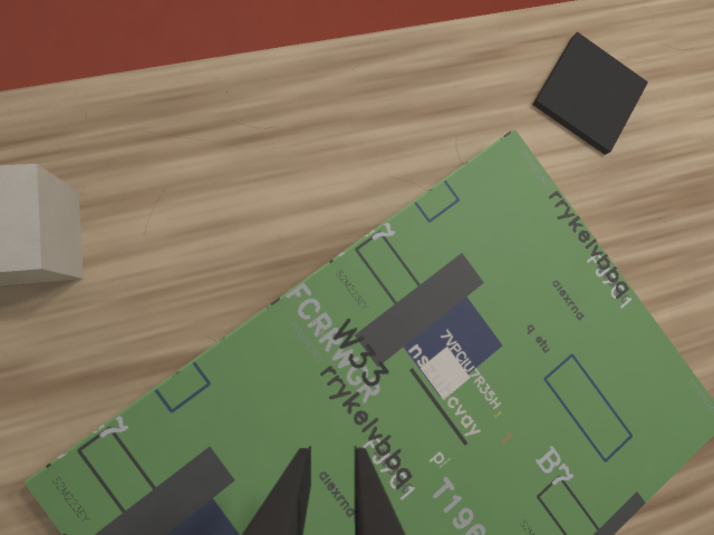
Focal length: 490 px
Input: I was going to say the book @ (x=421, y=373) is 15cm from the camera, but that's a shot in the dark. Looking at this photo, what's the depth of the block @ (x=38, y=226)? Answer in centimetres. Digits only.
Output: 16.8
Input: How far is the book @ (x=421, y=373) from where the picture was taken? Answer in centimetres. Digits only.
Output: 20.3
